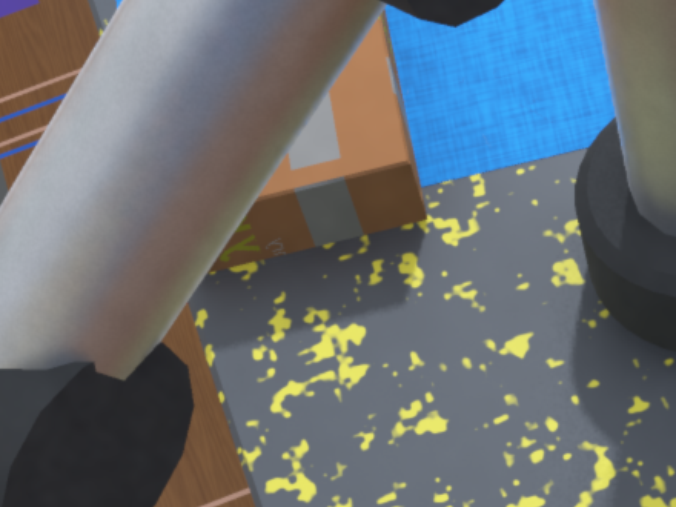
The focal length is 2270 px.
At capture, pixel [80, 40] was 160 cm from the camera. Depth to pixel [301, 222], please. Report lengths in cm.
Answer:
65.3
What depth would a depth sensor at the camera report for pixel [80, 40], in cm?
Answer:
160
